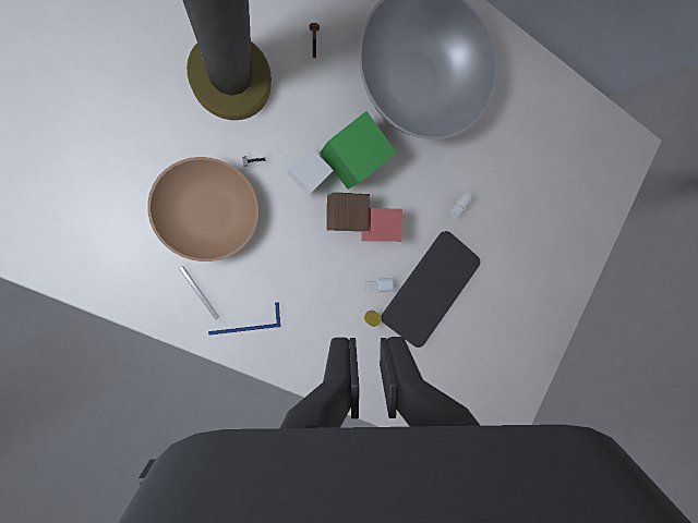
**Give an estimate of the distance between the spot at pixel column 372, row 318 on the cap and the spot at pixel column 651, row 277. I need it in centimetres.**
154.7

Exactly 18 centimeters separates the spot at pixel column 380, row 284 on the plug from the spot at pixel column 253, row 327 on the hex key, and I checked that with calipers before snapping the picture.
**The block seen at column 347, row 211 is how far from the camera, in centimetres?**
45.9

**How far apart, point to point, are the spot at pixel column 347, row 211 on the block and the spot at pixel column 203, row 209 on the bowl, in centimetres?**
18.1

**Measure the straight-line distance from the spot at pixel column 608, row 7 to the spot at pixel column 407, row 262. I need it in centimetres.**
59.2

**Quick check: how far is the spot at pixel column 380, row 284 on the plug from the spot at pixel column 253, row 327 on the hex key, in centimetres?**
18

